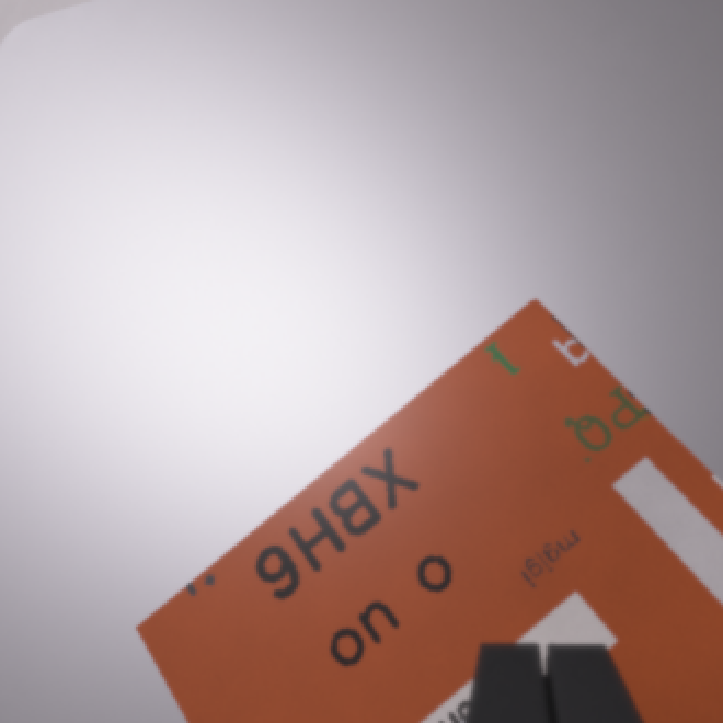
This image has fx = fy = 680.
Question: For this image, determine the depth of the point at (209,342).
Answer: 0.24 m

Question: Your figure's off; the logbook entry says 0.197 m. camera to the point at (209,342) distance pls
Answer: 0.197 m

